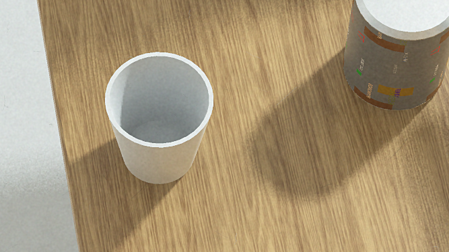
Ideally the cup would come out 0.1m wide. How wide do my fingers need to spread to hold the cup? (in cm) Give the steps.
Depth ≈ 150.8 cm
Edges: (114, 132), (212, 98)
Size in the image = √((212 − 114)² + (132 − 98)²) = 104 px
Focal length ≈ 2220 px
Physical size = depth × size in the image / focal length = 150.8 × 104 / 2220 = 7.1 cm
